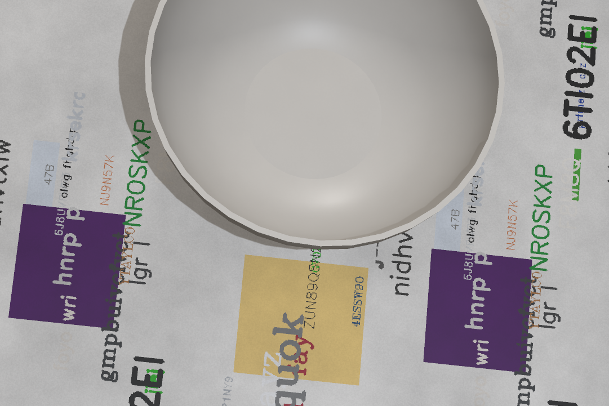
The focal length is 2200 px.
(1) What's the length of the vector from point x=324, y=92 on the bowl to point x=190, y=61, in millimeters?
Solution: 77
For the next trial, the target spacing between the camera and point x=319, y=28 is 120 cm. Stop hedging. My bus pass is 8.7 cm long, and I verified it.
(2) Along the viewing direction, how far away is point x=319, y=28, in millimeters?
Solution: 1190
